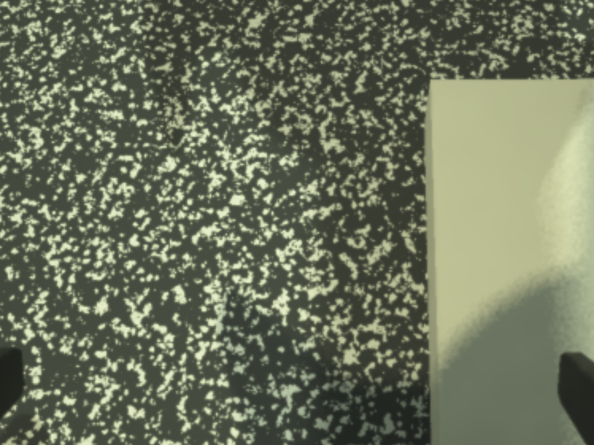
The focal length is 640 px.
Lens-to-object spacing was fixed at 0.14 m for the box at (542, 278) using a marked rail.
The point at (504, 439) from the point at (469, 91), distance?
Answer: 0.084 m
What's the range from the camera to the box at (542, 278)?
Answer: 0.14 m
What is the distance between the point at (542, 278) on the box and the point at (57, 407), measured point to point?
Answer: 0.124 m
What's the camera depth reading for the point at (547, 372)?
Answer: 0.133 m
